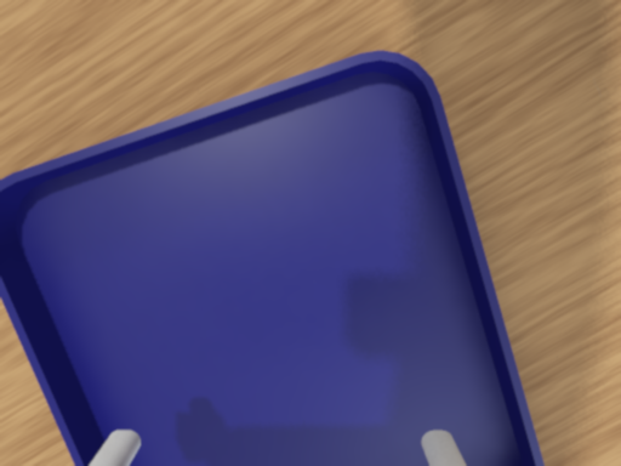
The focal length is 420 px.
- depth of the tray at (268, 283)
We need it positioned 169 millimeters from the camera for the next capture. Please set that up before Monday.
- 208 millimeters
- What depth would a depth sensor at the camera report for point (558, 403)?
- 221 millimeters
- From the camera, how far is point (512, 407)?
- 207 millimeters
